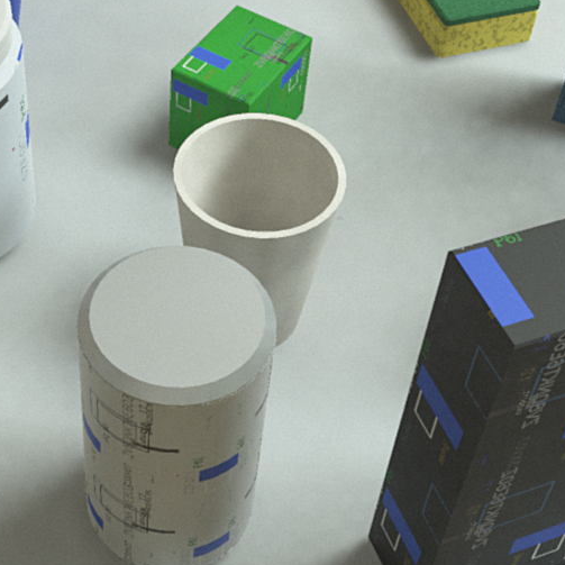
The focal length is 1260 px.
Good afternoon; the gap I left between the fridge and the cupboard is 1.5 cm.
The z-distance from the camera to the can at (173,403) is 40 cm.
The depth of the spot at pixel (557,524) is 47 cm.
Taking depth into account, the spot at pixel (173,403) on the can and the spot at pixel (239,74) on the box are 24 cm apart.
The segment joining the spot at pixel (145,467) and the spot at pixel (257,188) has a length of 16 cm.
